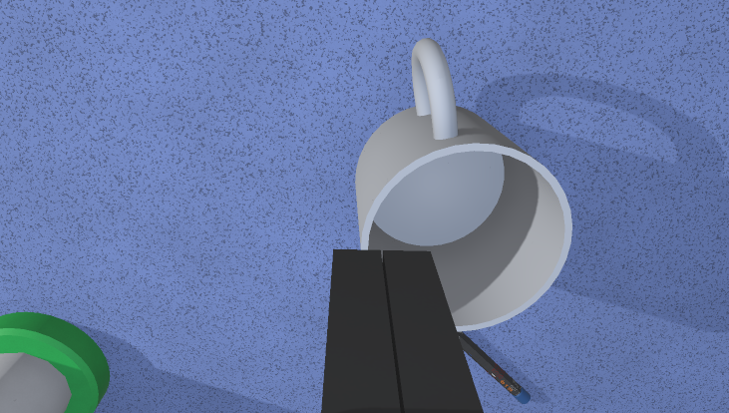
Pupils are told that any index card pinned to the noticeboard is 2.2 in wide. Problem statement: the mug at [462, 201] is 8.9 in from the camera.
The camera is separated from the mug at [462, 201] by 8.9 in.
